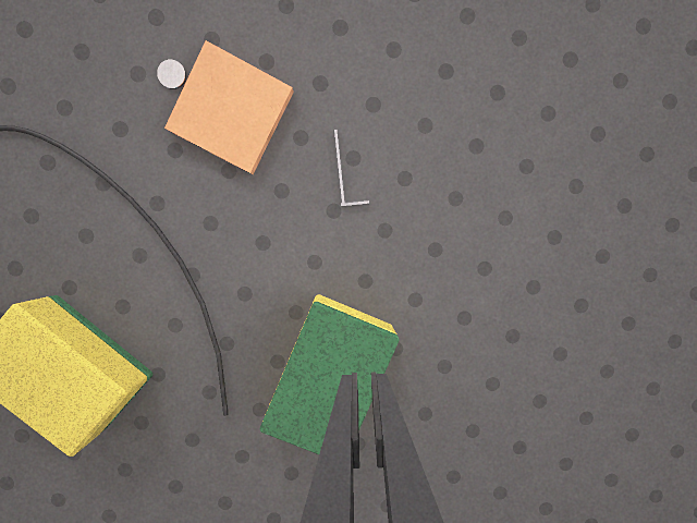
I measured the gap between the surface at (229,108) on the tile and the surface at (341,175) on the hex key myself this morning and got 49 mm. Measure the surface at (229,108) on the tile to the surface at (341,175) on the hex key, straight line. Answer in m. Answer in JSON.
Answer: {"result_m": 0.049}
